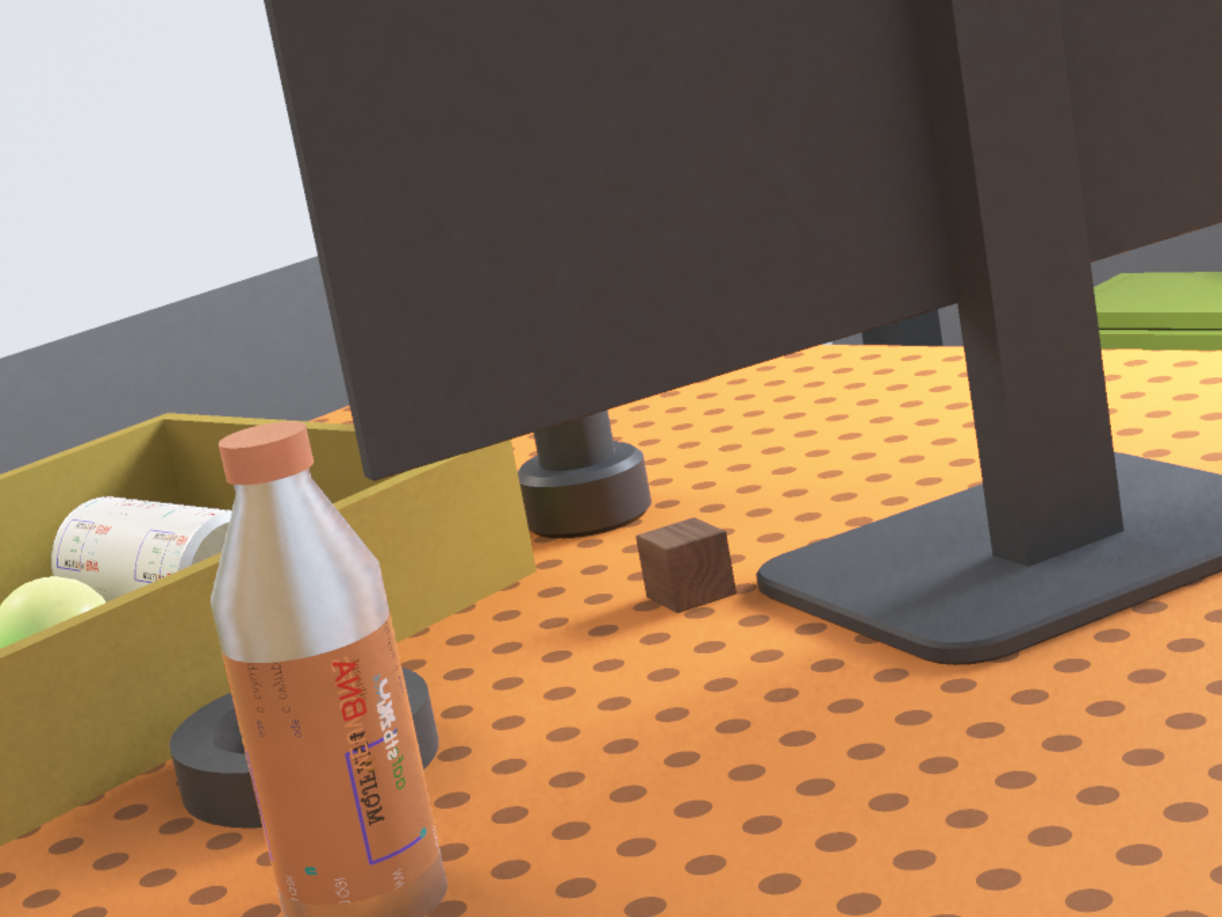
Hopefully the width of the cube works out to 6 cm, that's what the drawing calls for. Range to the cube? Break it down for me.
True span: about 4.3 cm
Opposite edges: (644, 577), (729, 552)
Span in the image = sqrt((729 - 644)^2 + (577 - 552)^2) = 89 px
Focal length: about 2030 px
Distance = focal length * true span / span in the image = 2030 * 4.3 / 89 = 98.1 cm
